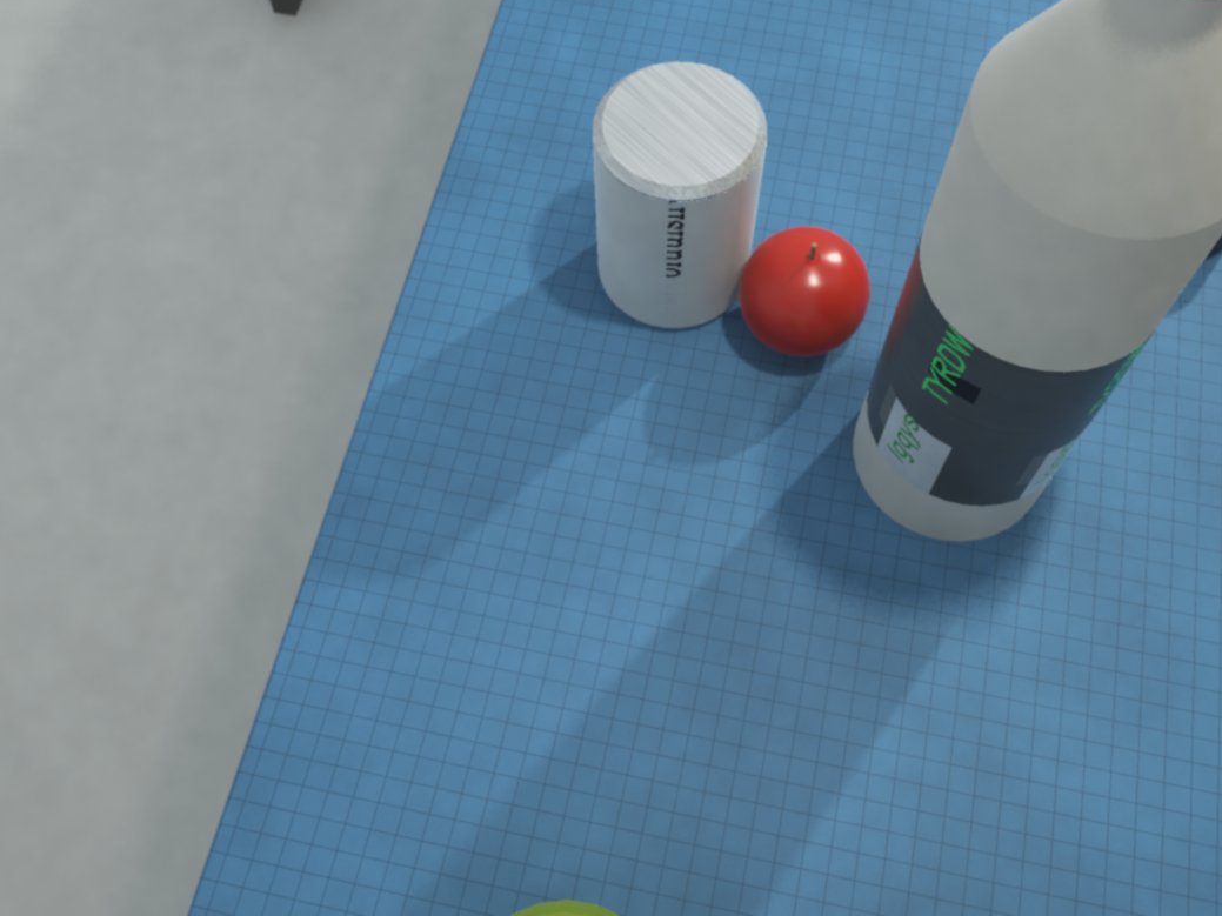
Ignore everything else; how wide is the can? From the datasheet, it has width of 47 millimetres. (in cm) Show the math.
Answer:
Real span = 4.7 cm (as stated)
There's nothing to calculate: the width is 4.7 cm.
